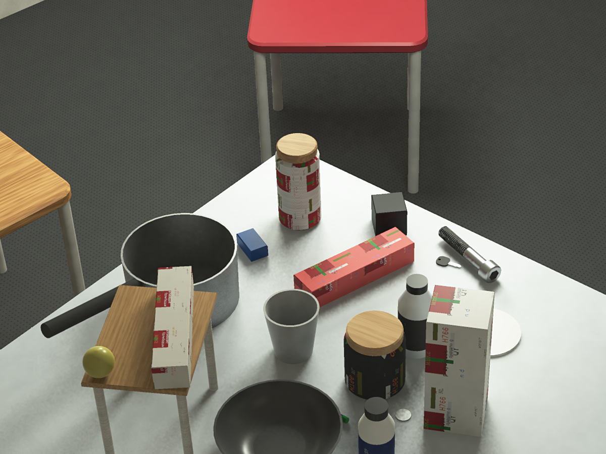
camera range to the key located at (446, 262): 7 feet
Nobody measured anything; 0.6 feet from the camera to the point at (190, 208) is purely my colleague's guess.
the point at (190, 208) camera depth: 11.9 feet
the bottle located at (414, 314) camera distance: 6.3 feet
